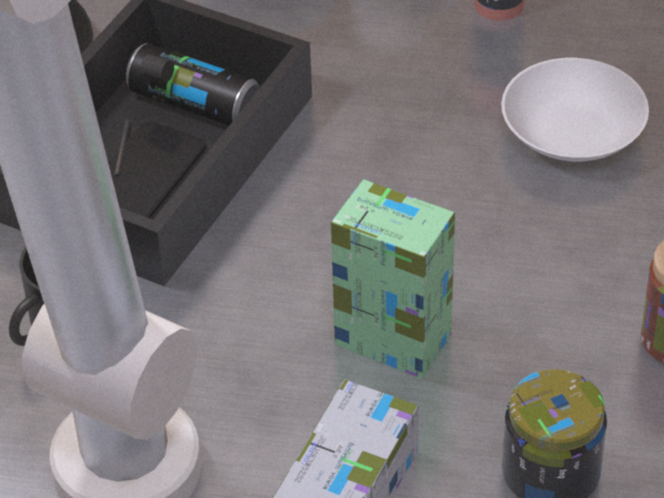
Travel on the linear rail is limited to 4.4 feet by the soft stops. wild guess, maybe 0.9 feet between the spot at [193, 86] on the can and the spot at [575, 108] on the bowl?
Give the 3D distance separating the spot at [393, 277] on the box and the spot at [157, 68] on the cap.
1.4 feet
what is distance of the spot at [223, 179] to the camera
6.5 feet
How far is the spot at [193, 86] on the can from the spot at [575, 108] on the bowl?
1.3 feet
